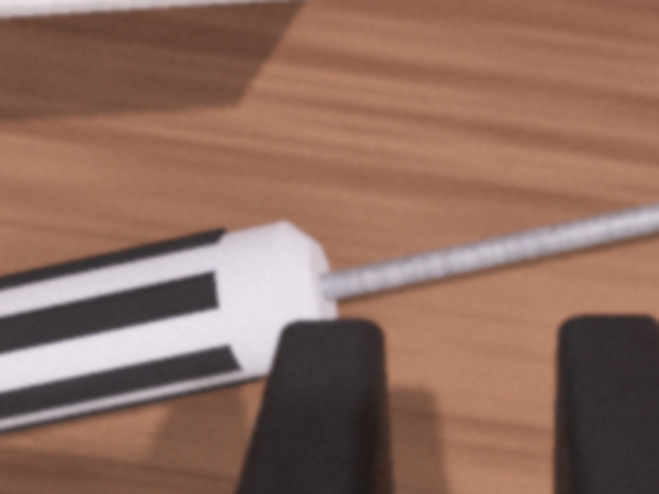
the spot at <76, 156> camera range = 17.8 centimeters.
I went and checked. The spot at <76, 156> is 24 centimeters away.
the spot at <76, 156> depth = 24 centimeters.
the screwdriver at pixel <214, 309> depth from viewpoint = 22.2 centimeters.
